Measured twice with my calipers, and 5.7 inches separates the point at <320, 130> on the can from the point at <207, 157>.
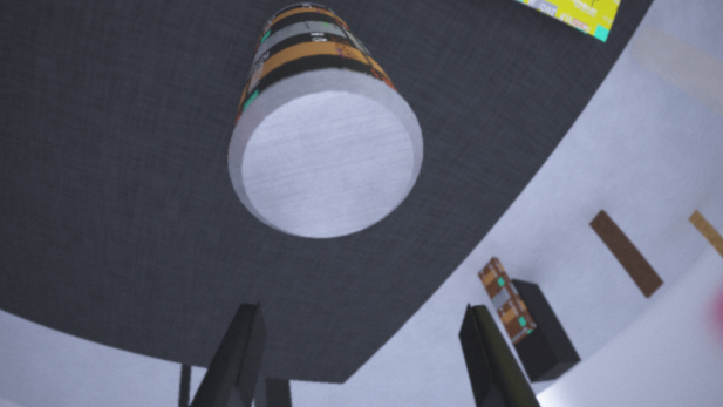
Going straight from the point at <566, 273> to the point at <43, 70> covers 86.7 inches.
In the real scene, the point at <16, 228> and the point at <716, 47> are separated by 88.6 inches, point to point.
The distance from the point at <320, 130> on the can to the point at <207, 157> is 5.7 inches.
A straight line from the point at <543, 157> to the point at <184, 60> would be 9.3 inches long.
